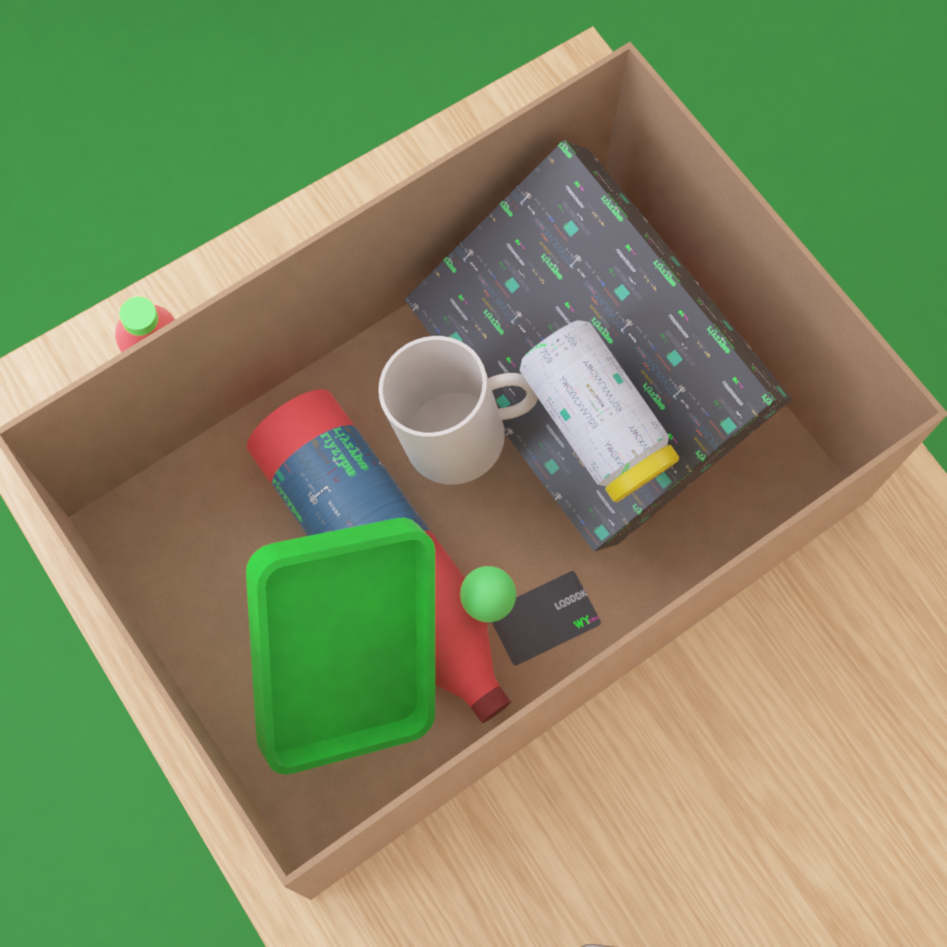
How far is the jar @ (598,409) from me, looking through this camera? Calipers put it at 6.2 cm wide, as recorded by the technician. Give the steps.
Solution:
Physical size ≈ 6.2 cm, as given
Endpoints: (562, 433), (633, 385)
Apparent size = √((633 - 562)² + (433 - 385)²) = 86 px
Focal length ≈ 1480 px
Distance from the camera = focal length × physical size / apparent size = 1480 × 6.2 / 86 = 106.7 cm
